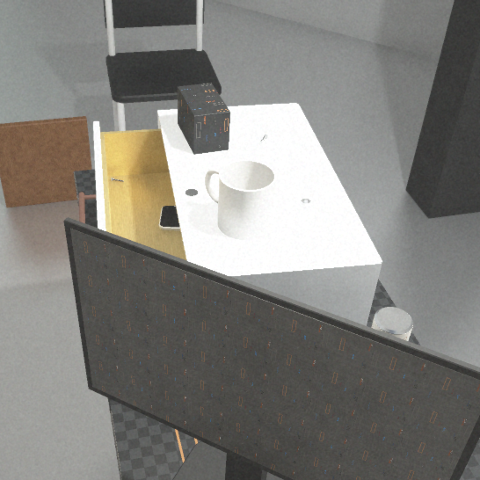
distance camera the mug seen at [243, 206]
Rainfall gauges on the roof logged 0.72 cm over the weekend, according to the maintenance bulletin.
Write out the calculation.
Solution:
Actual size: about 9.5 cm
Edge pixels: (214, 200), (273, 200)
Apparent size = 273 - 214 = 59 px
Focal length: about 670 px
Depth = focal length * actual size / apparent size = 670 * 9.5 / 59 = 107.9 cm
